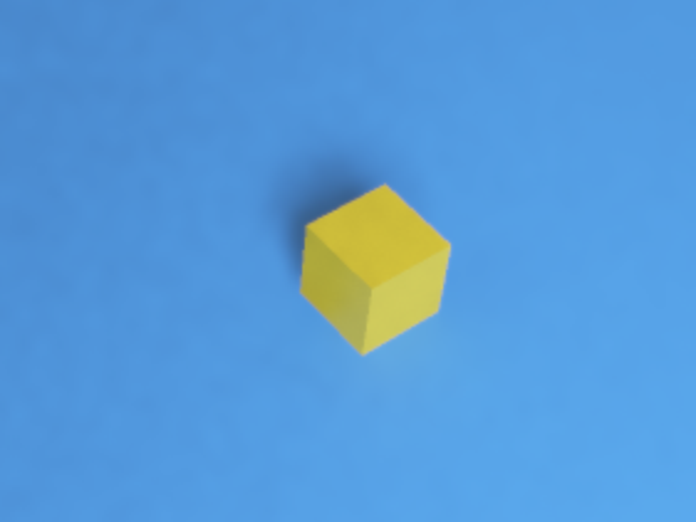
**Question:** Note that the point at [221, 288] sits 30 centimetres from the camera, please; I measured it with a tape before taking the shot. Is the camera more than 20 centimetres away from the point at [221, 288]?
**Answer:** yes

